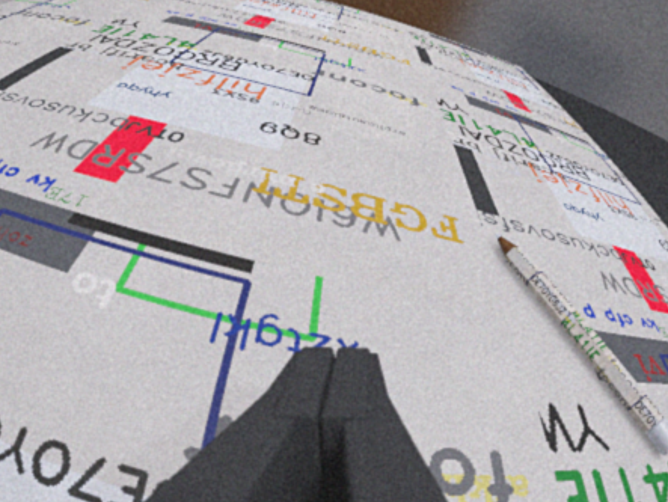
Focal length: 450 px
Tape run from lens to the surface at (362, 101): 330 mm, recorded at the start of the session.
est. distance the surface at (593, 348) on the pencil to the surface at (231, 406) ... 148 mm
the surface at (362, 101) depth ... 330 mm
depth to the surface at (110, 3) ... 390 mm
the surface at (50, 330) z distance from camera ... 121 mm
